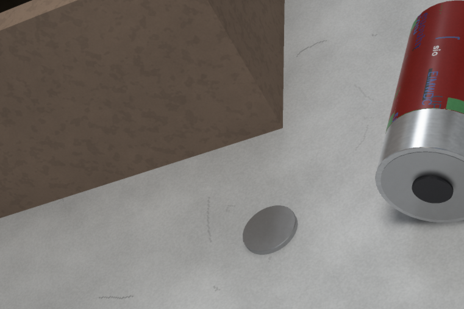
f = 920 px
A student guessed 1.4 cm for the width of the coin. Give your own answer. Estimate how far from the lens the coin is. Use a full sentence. The depth at the coin is 29.6 cm.
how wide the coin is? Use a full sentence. The true width of the coin is 1.8 cm.
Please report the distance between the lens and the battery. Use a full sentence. The depth at the battery is 25.3 cm.
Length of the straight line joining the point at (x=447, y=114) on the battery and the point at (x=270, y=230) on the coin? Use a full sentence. A string stretched from the point at (x=447, y=114) on the battery to the point at (x=270, y=230) on the coin would measure 7.3 cm.
